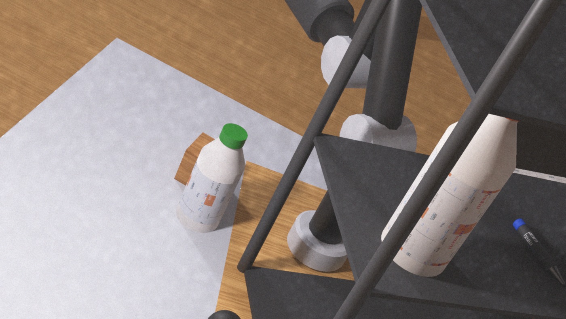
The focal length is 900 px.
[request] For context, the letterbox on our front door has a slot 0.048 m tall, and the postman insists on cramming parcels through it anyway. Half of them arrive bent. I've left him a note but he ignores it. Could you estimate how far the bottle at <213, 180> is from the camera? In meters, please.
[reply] 1.031
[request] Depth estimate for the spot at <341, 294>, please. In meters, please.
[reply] 1.083
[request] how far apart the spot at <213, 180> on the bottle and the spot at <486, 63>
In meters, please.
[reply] 0.41
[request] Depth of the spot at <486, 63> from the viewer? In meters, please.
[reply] 0.716
